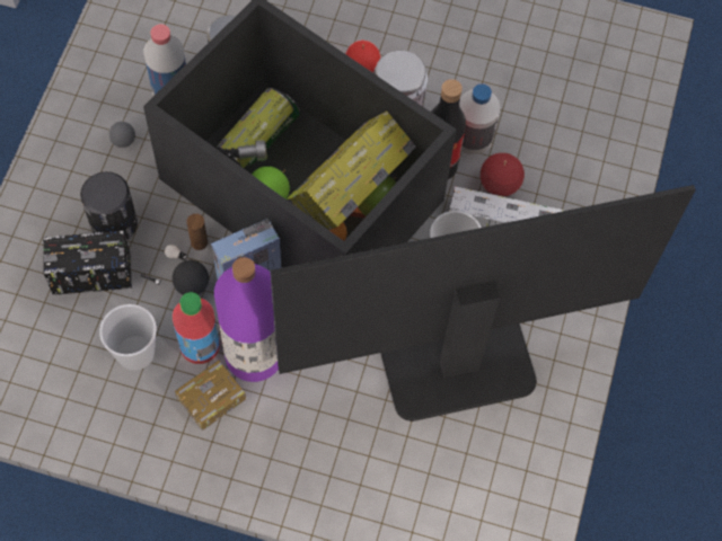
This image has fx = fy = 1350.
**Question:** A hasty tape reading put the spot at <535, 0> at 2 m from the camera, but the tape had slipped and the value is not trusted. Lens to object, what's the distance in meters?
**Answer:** Around 2.3 m.

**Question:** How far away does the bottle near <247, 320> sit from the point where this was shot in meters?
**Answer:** Around 1.8 m.

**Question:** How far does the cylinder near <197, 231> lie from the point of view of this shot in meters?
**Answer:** Around 2.1 m.

